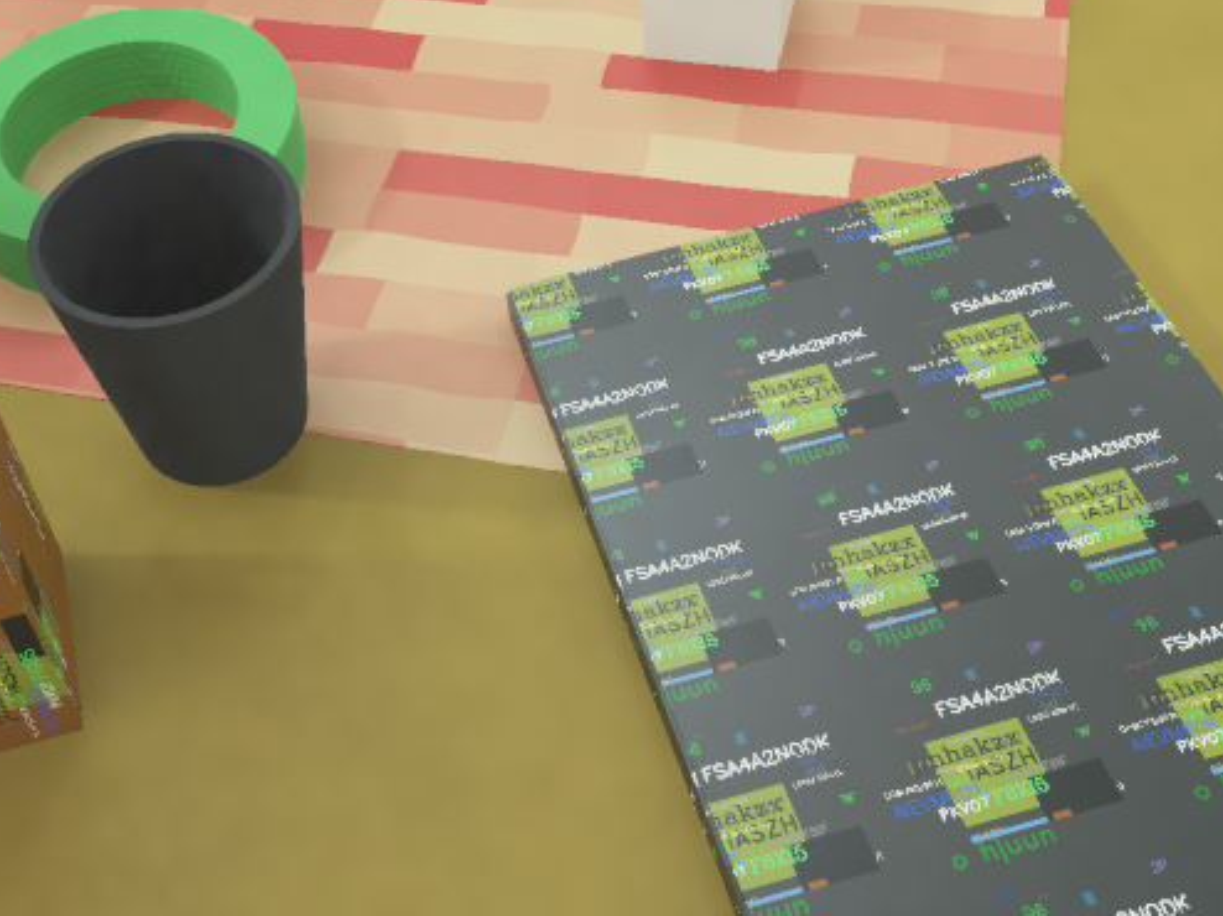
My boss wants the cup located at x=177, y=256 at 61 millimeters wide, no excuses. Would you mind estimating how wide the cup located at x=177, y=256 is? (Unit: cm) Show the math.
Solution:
Distance ≈ 42.5 cm
Edges: (90, 370), (300, 238)
Apparent size = √((300 − 90)² + (370 − 238)²) = 248 px
Focal length ≈ 1740 px
Actual size = distance × apparent size ÷ focal length = 42.5 × 248 ÷ 1740 = 6.1 cm
